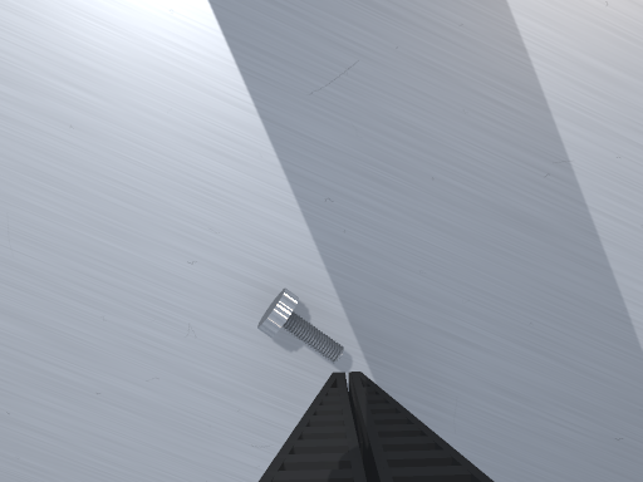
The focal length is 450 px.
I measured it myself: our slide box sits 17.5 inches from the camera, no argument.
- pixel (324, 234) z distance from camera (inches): 5.4
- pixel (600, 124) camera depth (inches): 5.2
